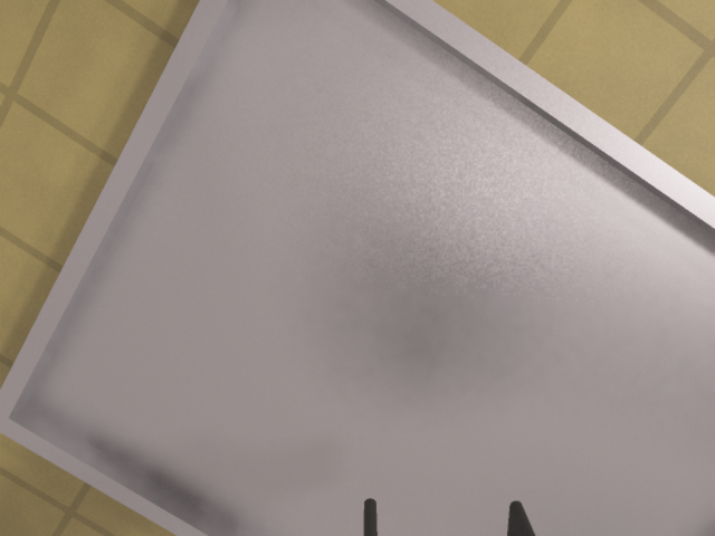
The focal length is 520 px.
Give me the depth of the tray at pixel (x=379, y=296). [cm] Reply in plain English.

The camera is 20.1cm from the tray at pixel (x=379, y=296).

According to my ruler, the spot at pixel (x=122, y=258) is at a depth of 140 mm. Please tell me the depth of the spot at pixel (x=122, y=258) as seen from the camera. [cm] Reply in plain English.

From what you told me, 14cm.

